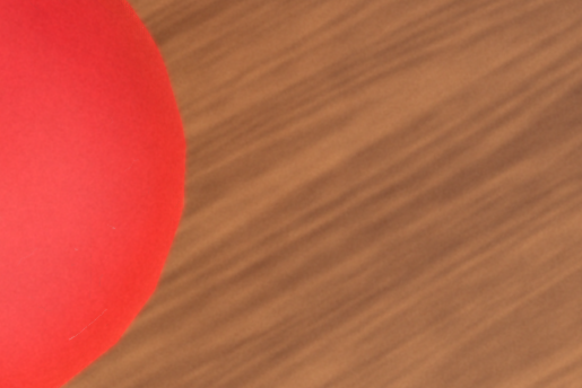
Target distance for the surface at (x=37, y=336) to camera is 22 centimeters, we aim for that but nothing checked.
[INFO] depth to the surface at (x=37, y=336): 17.7 centimeters
